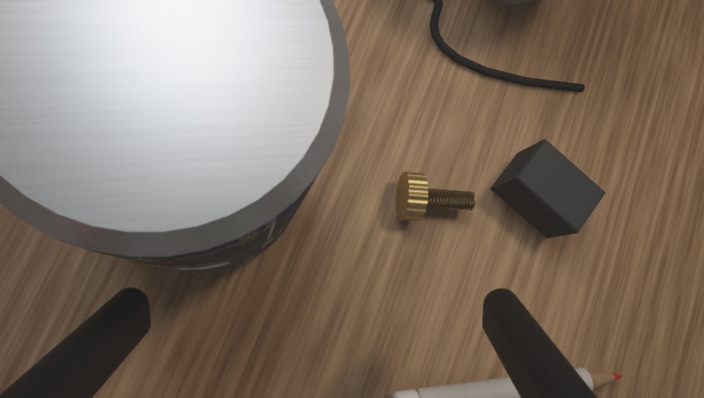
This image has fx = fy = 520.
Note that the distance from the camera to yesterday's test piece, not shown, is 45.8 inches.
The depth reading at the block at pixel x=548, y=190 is 7.9 inches.
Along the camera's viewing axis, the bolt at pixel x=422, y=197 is 7.7 inches out.
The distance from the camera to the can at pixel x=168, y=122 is 3.6 inches.
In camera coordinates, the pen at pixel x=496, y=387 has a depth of 7.8 inches.
